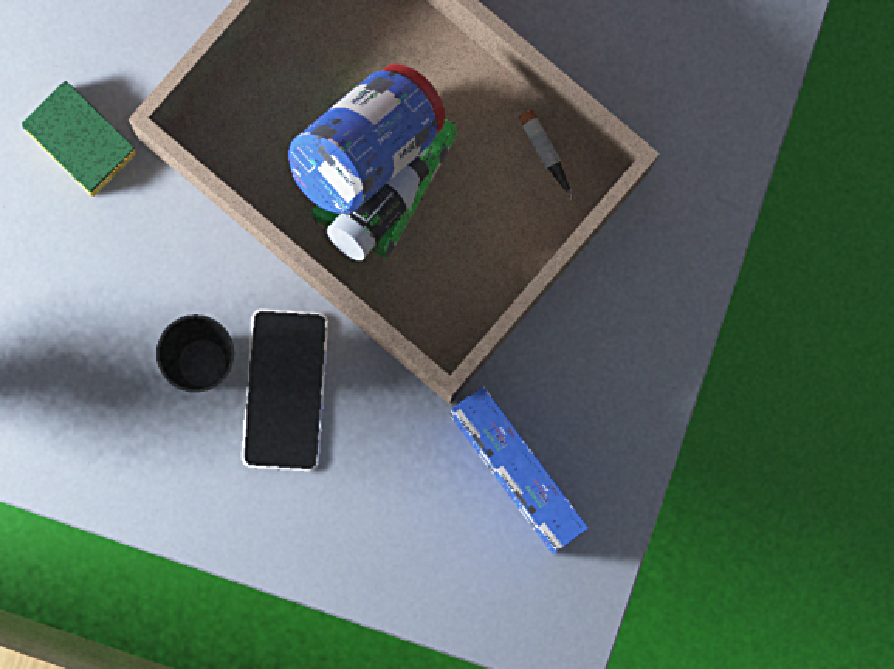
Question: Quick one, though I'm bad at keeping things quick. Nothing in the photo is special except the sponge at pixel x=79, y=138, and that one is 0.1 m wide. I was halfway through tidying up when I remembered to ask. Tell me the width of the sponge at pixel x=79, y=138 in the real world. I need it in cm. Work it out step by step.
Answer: True span ≈ 10.0 cm (your figure)
There's nothing to calculate: the width is 10.0 cm.
